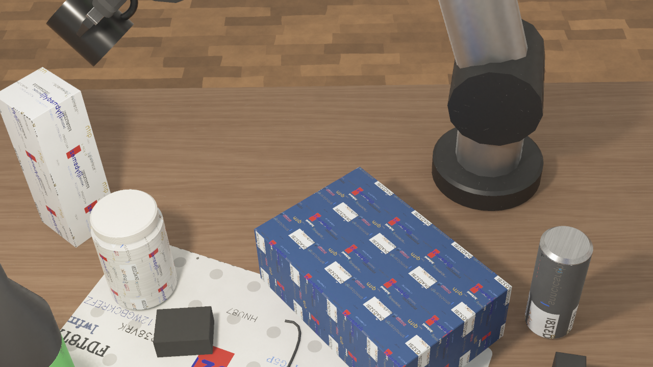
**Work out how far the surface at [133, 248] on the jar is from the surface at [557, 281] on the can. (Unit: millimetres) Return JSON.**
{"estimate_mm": 448}

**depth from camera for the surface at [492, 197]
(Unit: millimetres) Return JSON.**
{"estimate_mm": 1080}

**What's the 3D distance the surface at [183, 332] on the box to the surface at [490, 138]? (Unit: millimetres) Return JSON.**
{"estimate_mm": 421}

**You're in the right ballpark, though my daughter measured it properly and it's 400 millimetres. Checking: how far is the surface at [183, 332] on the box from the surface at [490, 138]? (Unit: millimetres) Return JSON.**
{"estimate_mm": 400}

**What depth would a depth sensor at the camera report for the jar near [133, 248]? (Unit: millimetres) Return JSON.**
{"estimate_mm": 886}

